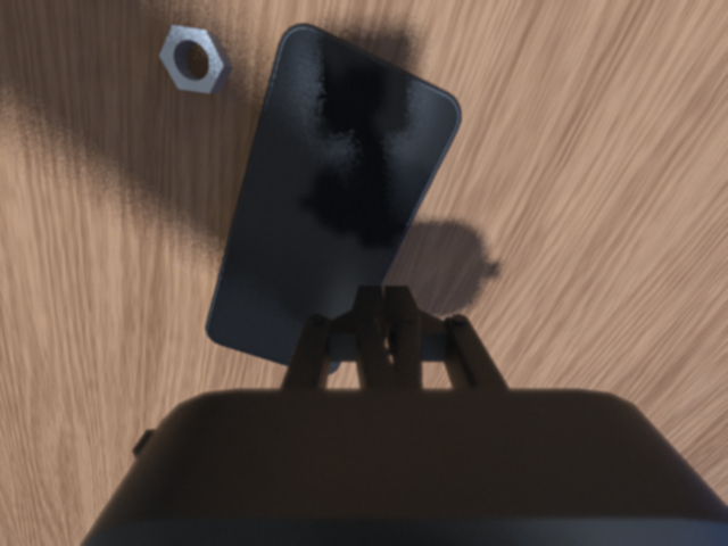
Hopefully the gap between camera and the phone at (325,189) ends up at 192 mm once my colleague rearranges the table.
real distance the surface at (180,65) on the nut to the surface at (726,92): 208 mm.
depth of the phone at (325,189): 144 mm.
